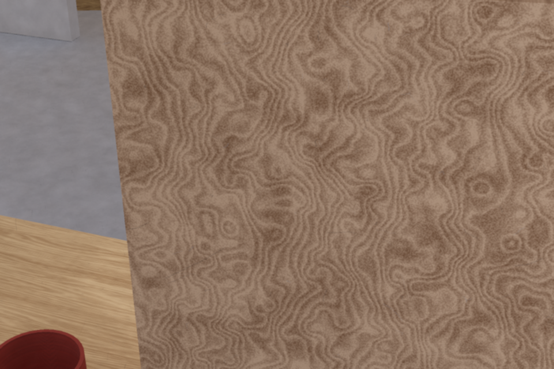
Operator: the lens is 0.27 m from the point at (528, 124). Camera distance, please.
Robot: 0.27 m.
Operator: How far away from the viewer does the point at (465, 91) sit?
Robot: The camera is 0.269 m from the point at (465, 91).
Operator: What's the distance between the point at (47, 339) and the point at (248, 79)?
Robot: I get 0.323 m.
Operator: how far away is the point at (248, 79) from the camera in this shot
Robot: It's 0.279 m away.
